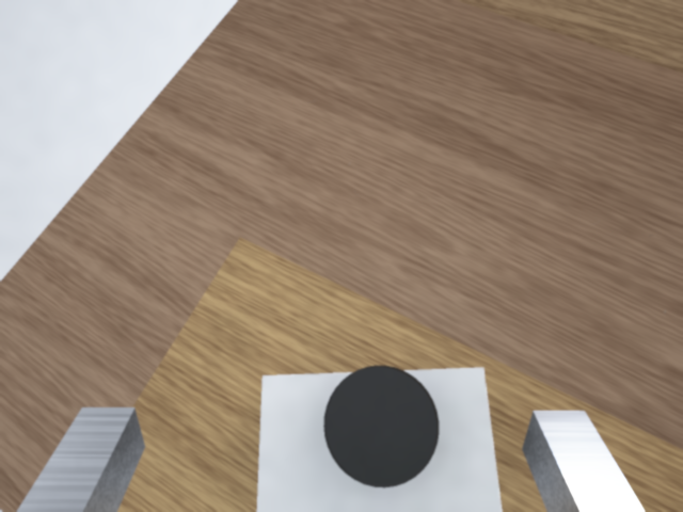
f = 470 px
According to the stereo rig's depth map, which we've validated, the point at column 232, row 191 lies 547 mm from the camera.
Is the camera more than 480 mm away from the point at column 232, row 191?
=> yes
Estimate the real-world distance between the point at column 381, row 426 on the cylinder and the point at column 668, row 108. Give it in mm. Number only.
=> 471
